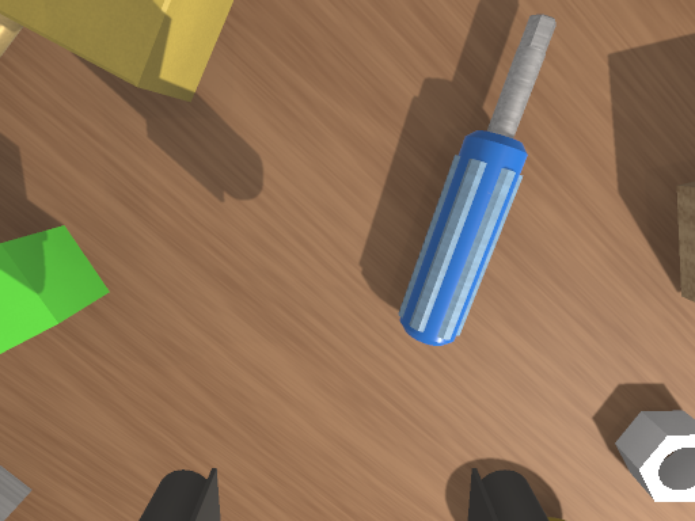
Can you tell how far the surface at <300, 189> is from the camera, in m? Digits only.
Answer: 0.169
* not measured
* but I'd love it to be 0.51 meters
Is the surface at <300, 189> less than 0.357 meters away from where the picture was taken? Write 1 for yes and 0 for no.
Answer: 1
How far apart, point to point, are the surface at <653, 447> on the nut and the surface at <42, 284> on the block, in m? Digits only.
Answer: 0.239
